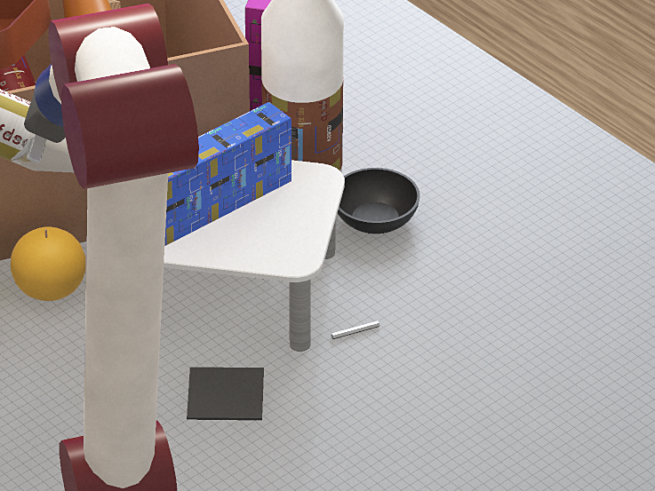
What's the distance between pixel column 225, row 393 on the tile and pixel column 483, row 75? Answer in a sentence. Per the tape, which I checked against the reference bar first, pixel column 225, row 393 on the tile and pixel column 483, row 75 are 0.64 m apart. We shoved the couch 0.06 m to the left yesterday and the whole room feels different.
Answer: From pixel column 225, row 393 on the tile to pixel column 483, row 75 it is 0.64 m.
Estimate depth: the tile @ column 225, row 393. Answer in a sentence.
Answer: The z-distance from the camera to the tile @ column 225, row 393 is 3.29 m.
